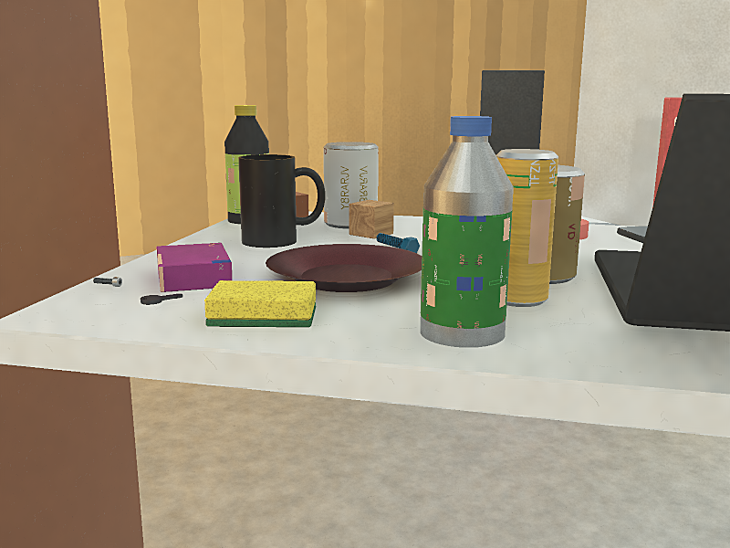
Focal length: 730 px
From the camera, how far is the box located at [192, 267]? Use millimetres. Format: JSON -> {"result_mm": 686}
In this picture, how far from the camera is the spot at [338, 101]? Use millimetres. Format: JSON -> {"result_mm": 4527}
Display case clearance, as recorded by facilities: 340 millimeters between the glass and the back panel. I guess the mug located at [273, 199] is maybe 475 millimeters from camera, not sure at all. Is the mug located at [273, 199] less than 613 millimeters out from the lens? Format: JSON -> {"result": false}
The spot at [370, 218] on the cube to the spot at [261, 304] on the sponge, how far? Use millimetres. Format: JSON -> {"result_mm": 357}
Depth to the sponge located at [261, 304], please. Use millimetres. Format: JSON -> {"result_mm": 583}
